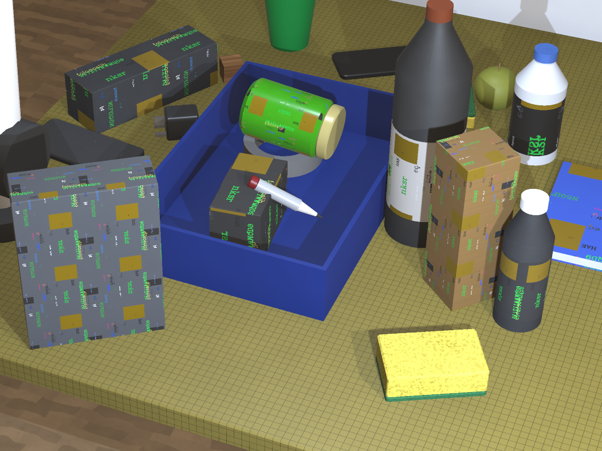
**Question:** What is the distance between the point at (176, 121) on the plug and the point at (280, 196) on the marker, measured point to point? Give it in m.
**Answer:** 0.27

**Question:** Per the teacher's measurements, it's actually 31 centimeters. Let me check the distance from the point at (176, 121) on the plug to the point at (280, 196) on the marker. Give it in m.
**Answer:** 0.31

